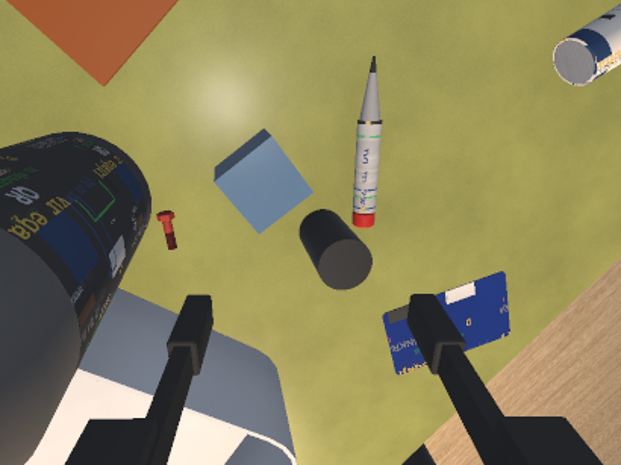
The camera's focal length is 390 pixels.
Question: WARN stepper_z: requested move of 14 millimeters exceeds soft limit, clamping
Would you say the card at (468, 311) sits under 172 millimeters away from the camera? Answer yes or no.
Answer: No.

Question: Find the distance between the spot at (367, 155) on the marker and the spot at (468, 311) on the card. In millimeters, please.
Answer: Approximately 137 millimeters.

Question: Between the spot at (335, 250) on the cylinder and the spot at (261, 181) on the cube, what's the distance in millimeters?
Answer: Approximately 46 millimeters.

